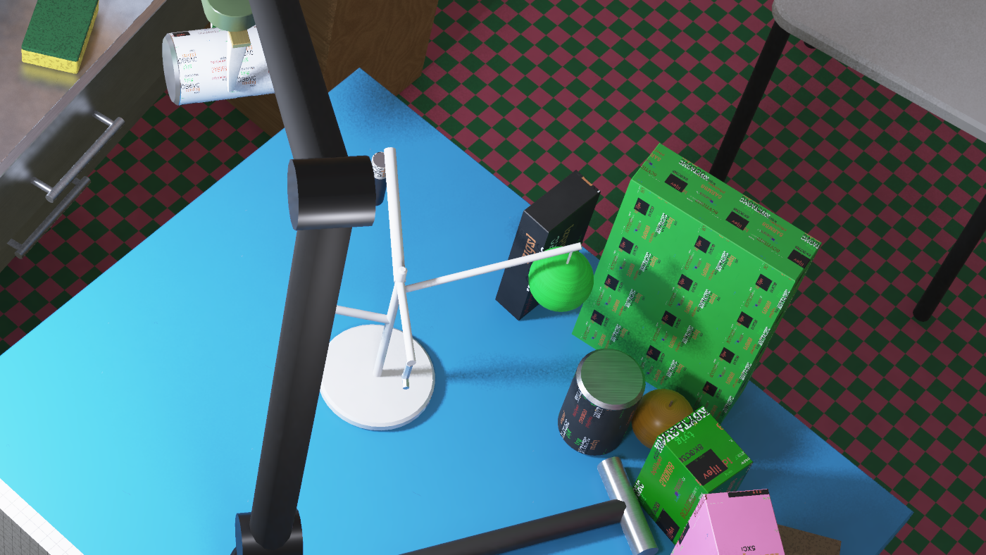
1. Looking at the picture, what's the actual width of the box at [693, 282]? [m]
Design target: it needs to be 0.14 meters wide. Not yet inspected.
0.2
